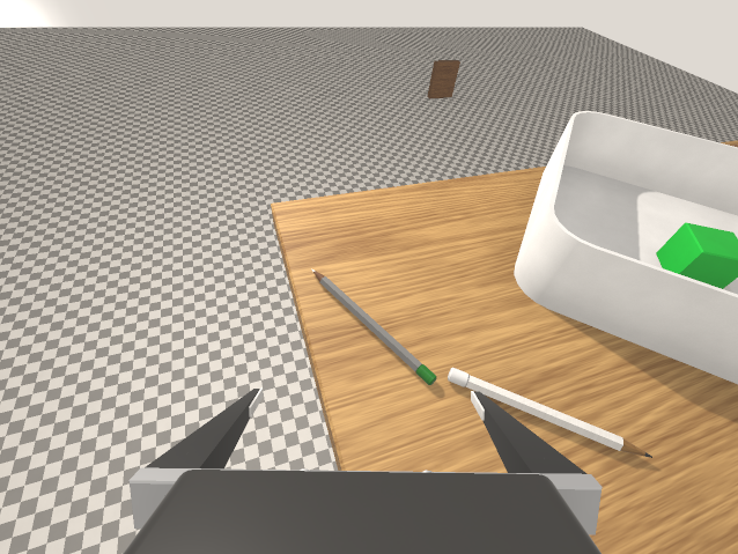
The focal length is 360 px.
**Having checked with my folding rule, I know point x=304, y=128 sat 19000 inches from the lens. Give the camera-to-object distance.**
It looks closer to 93.8 inches, so I'd double-check that 19000 inches.

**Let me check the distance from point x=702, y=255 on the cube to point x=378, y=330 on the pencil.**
Around 10.9 inches.

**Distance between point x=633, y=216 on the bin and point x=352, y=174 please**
71 inches or so.

